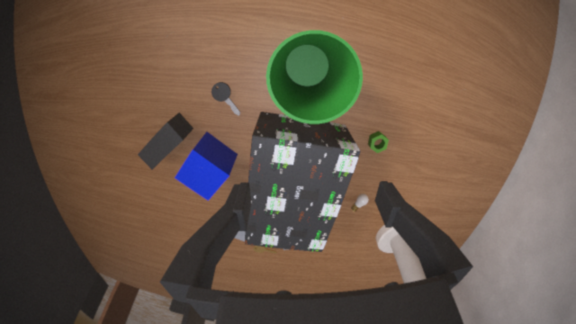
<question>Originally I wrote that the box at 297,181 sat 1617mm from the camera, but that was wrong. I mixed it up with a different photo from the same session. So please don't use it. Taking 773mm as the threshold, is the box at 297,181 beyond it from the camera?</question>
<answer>no</answer>
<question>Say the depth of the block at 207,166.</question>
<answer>approx. 277mm</answer>
